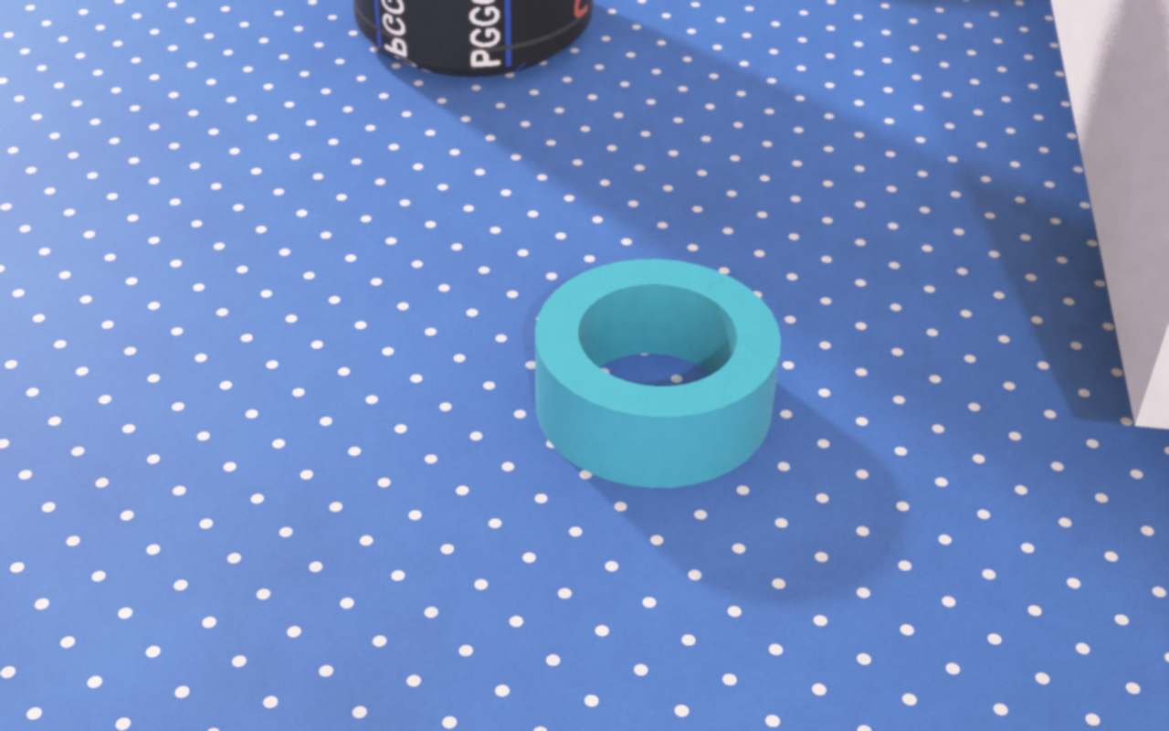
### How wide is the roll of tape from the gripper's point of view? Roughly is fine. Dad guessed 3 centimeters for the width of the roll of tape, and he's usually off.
About 5 centimeters

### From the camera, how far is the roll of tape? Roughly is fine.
About 30 centimeters

